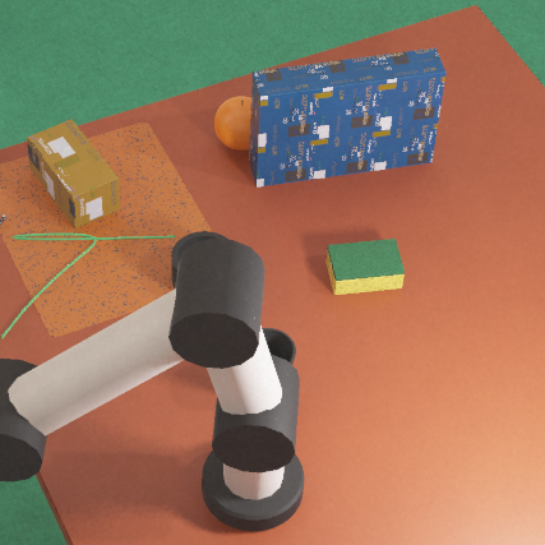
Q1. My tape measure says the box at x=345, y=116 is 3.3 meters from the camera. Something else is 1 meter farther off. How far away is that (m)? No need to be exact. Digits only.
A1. 4.3

